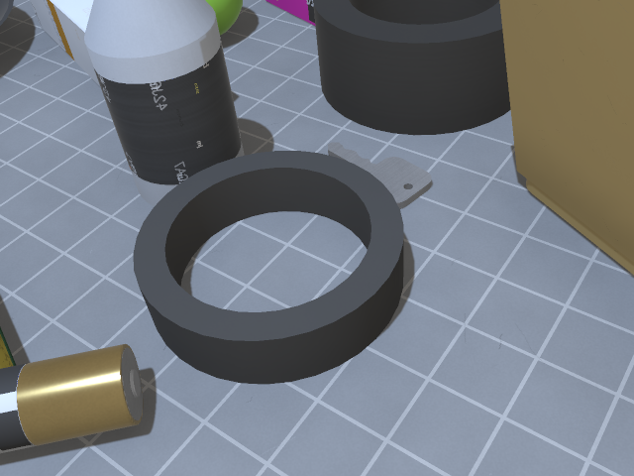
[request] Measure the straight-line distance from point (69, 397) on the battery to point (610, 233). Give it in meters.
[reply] 0.192 m
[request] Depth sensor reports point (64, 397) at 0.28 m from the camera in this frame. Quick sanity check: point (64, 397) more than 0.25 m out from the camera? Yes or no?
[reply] yes
